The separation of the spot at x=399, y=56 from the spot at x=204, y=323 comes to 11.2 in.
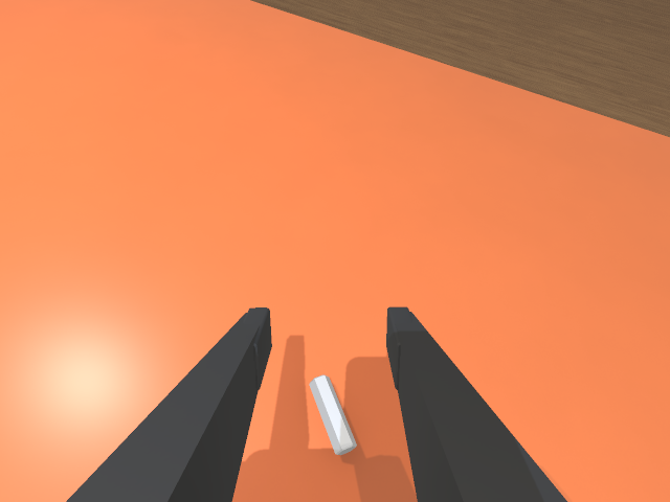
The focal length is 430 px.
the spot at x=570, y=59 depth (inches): 70.8
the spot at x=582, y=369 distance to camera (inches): 7.4
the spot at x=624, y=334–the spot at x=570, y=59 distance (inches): 78.8
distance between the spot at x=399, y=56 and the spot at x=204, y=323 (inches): 11.2
